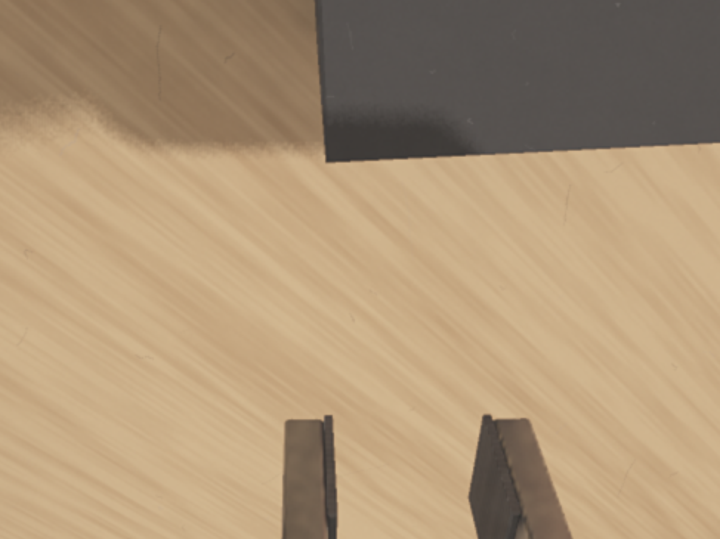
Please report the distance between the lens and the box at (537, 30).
That's 0.167m.
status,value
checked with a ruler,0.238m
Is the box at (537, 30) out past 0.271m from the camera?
No
